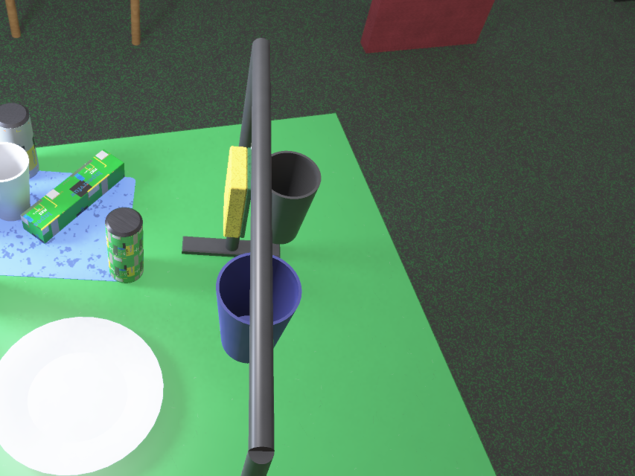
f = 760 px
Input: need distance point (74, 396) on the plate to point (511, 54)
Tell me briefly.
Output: Roughly 227 cm.
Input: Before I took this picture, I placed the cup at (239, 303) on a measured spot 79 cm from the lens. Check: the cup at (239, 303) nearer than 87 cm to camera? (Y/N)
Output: Y
